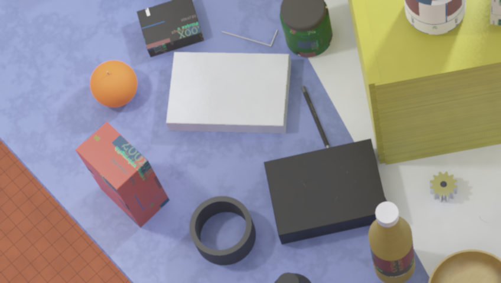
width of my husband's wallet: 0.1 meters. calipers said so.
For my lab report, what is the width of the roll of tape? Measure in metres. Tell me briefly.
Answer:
That'd be about 0.09 meters.
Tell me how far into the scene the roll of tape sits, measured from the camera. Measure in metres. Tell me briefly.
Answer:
2.13 meters, roughly.
